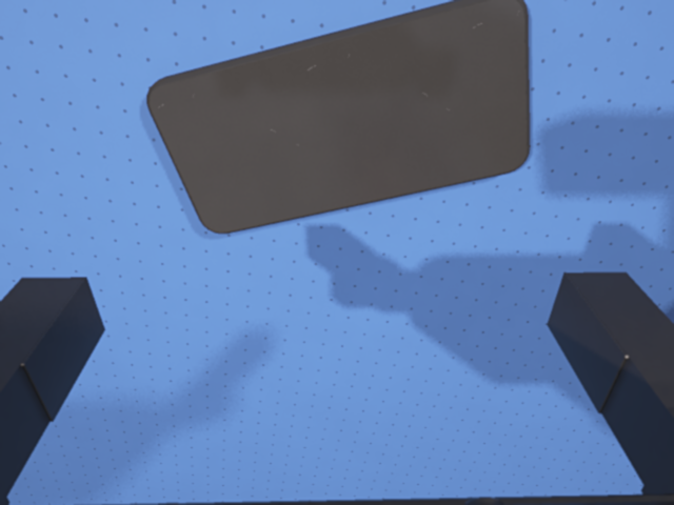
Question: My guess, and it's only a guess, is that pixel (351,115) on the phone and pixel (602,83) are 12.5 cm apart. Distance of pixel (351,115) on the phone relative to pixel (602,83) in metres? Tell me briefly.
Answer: Close to 0.099 metres.

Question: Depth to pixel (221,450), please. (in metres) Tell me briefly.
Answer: Roughly 0.315 metres from the viewpoint.

